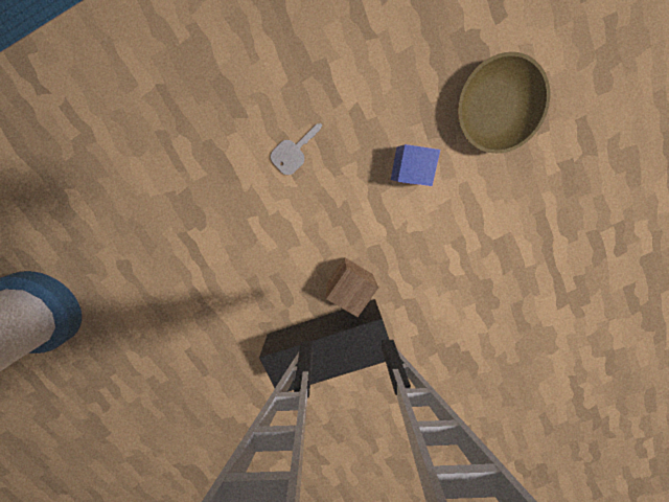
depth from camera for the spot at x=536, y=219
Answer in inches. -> 11.9
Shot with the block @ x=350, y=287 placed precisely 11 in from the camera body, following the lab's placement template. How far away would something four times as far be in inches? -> 44
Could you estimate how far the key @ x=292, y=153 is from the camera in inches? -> 10.8
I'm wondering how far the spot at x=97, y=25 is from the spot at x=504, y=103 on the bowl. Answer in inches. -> 14.4
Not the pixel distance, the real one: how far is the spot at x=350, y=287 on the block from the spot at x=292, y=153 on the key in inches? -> 5.5
